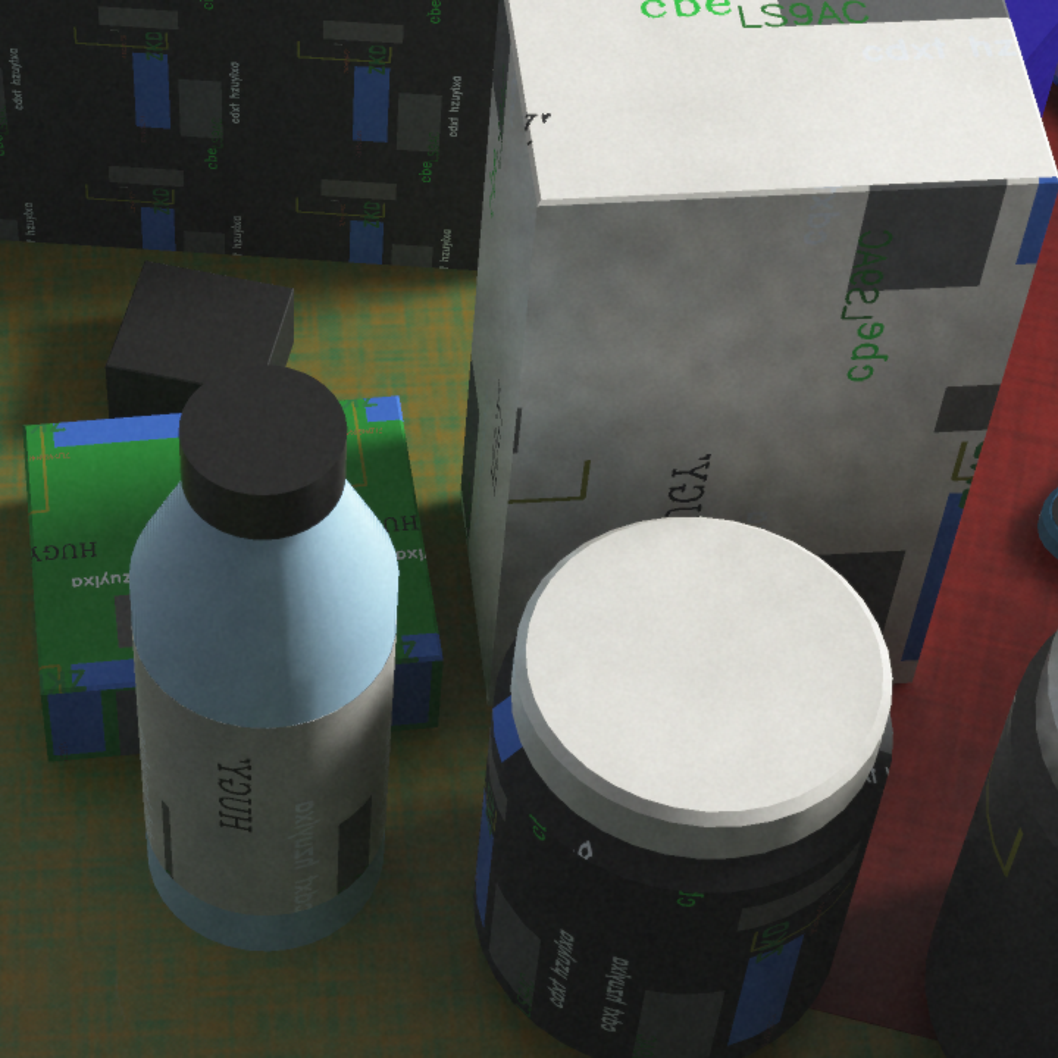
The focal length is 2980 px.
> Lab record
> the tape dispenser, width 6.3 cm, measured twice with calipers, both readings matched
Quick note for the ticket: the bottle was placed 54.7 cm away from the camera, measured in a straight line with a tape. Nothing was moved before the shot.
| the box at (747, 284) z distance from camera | 55.8 cm. |
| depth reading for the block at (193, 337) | 70.4 cm. |
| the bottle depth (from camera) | 54.7 cm. |
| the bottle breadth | 4.9 cm. |
